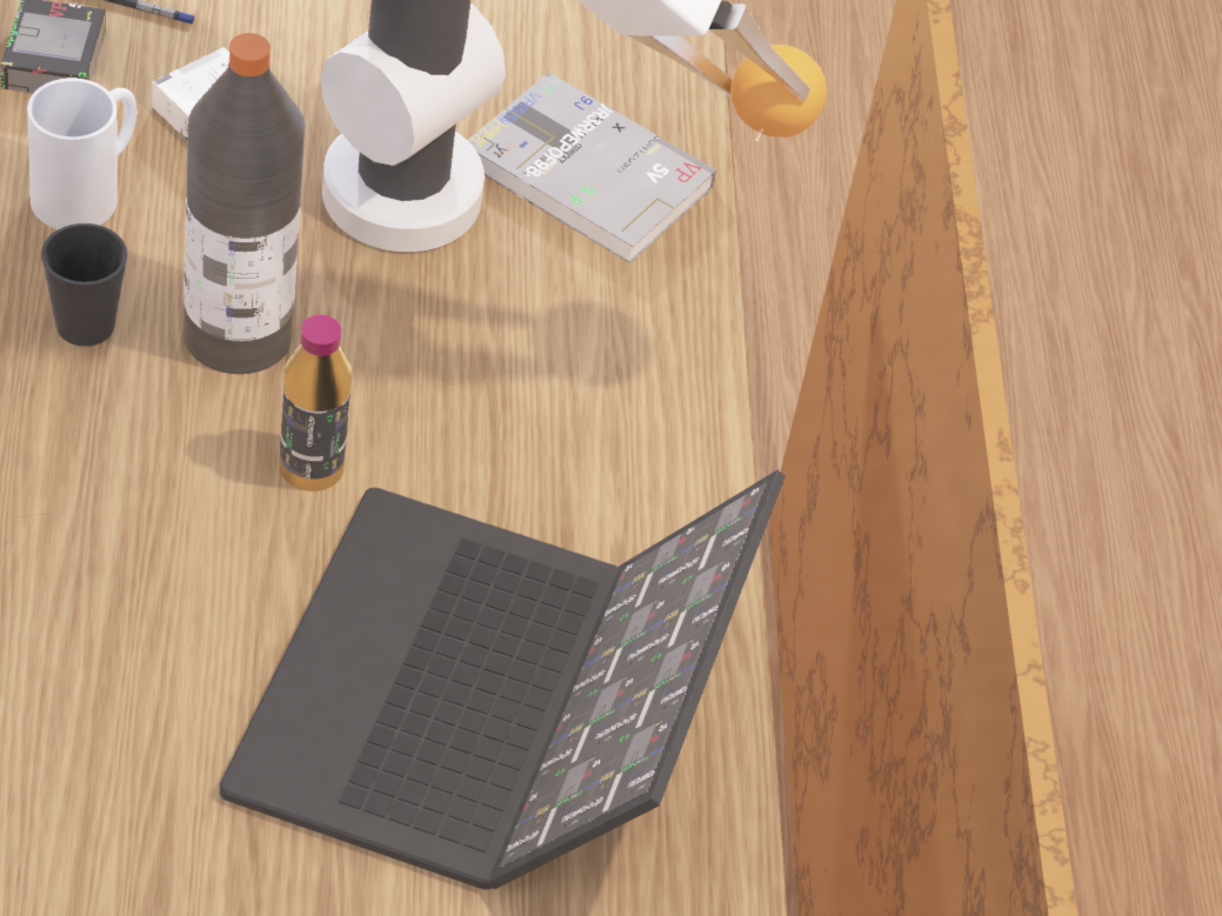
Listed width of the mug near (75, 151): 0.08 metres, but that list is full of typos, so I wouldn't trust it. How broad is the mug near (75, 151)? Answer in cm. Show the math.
Depth ≈ 257.1 cm
Endpoints: (29, 154), (119, 154)
Size in the image = 119 - 29 = 90 px
Focal length ≈ 3170 px
Actual size = depth · size in the image / focal length = 257.1 · 90 / 3170 = 7.3 cm
